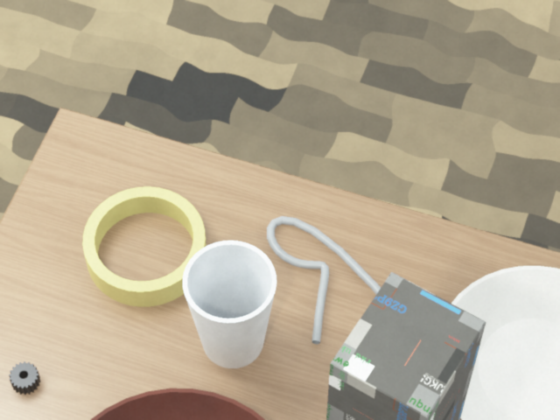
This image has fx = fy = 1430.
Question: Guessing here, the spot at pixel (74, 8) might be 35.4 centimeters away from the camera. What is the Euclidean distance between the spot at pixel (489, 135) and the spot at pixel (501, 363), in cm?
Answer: About 113.9 cm

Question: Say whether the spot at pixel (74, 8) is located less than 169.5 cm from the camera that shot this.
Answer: No

